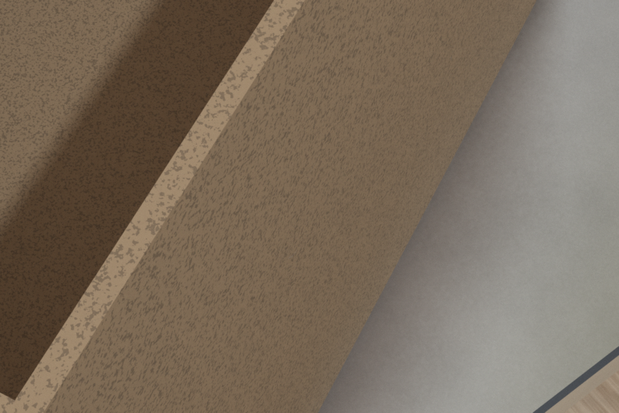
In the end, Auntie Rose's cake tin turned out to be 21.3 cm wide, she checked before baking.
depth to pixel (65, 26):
45.9 cm
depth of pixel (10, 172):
43.1 cm
